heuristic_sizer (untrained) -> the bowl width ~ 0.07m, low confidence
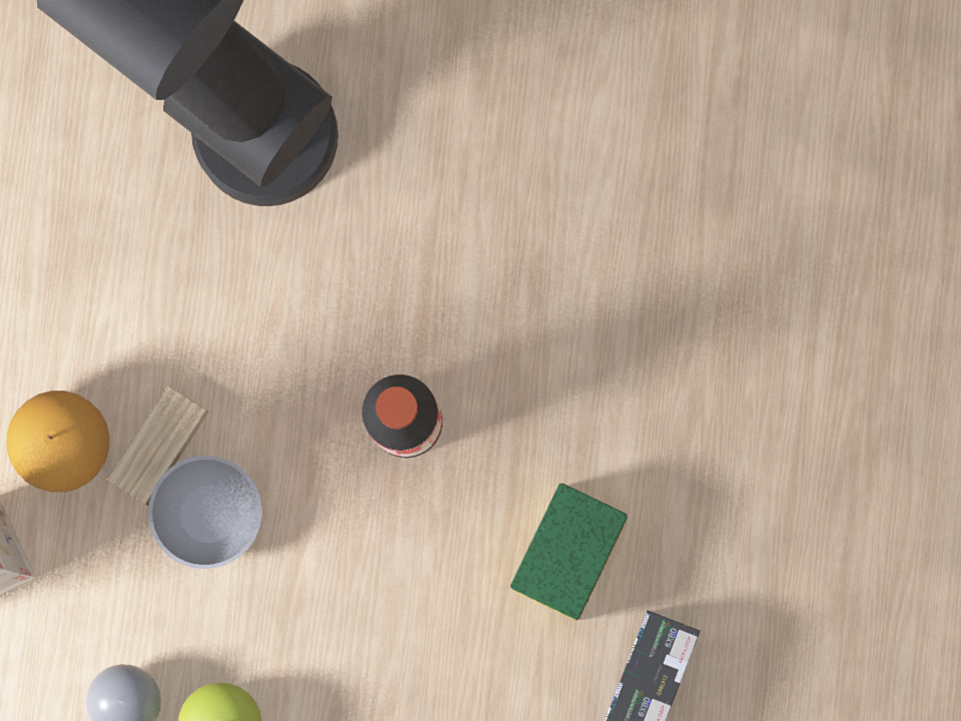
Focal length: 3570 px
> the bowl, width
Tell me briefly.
0.08m, roughly.
